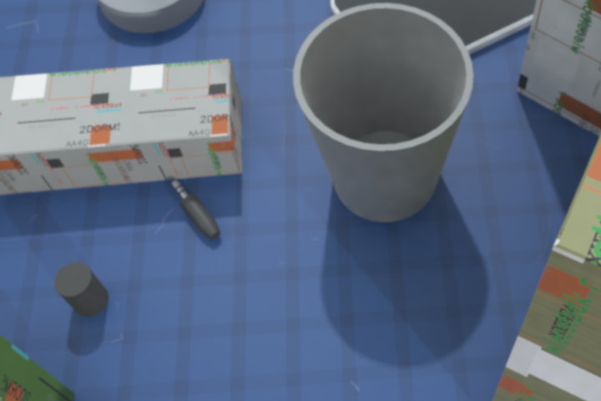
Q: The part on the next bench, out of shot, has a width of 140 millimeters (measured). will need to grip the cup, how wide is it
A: 75 millimeters
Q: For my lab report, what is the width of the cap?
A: 17 millimeters
